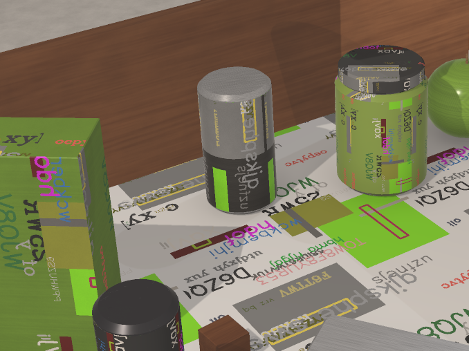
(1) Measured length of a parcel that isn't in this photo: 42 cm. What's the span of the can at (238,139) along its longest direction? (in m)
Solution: 0.134m
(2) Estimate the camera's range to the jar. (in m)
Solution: 0.947m
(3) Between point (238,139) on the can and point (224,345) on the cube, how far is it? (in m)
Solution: 0.215m
